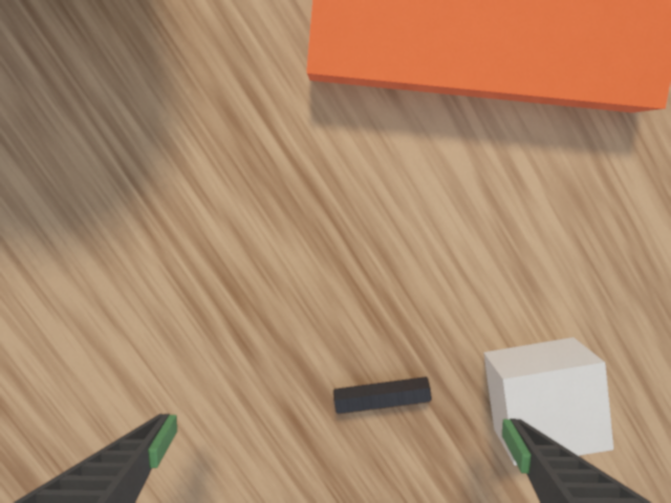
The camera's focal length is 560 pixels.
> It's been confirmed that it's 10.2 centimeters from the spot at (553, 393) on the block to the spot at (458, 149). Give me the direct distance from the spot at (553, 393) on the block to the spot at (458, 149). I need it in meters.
0.102
